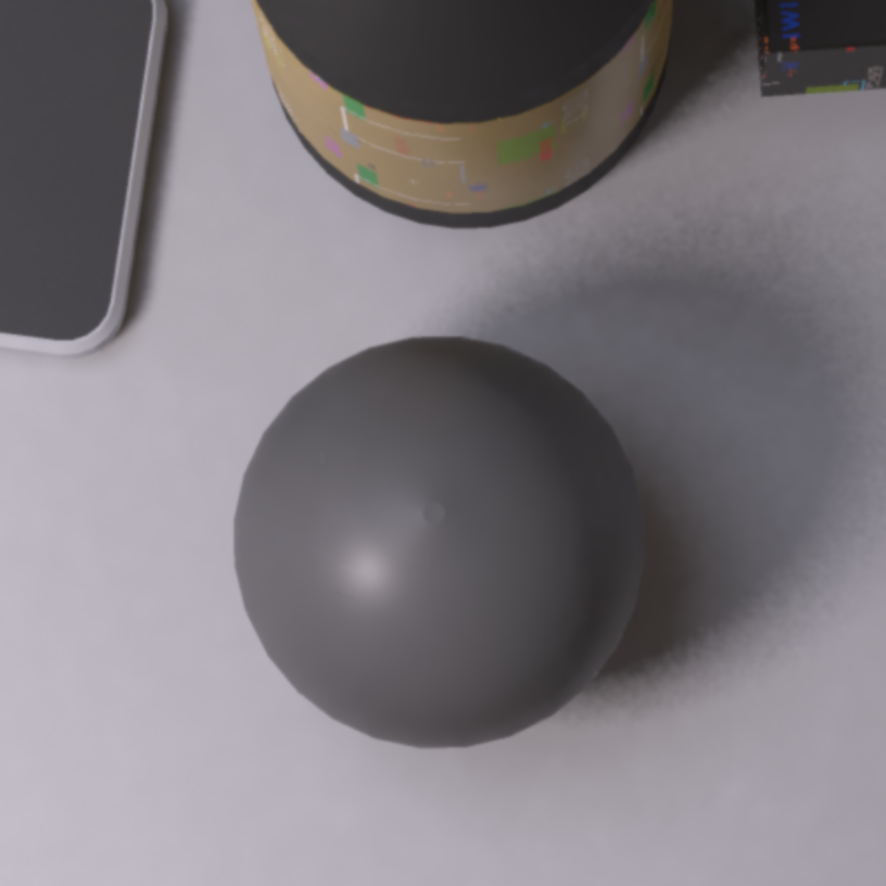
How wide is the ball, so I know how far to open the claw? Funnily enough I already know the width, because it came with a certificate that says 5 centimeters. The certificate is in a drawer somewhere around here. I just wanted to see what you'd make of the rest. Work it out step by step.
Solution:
Physical size ≈ 5.0 cm (given)
There's nothing to calculate: the width is 5.0 cm.
